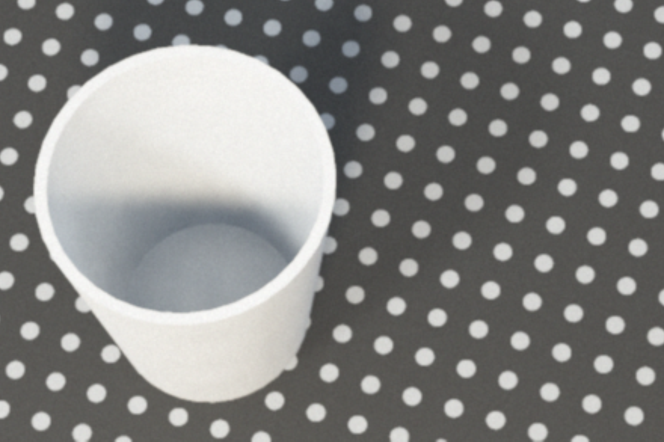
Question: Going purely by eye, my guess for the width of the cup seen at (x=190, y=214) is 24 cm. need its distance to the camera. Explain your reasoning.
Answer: Real span ~ 7.8 cm
Opposite edges: (86, 300), (321, 125)
Span in pixels = sqrt((321 - 86)**2 + (300 - 125)**2) = 293 px
Focal length ~ 3470 px
Depth = focal length * real span / span in pixels = 3470 * 7.8 / 293 = 92.4 cm
